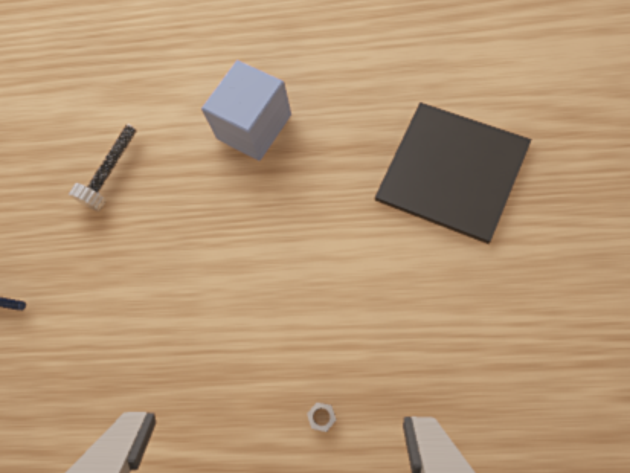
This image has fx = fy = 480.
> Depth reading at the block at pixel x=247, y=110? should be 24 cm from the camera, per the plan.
27 cm
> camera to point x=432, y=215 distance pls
26.7 cm
